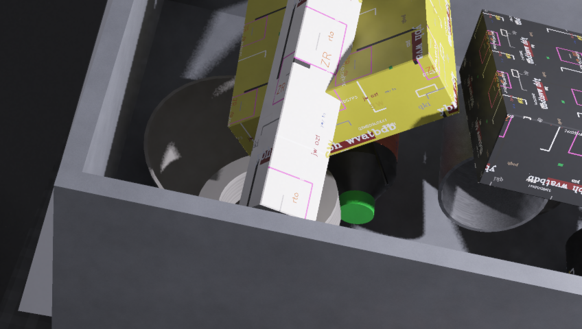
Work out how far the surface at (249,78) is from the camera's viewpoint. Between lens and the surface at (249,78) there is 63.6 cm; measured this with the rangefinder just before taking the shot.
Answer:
That's 63.6 cm.
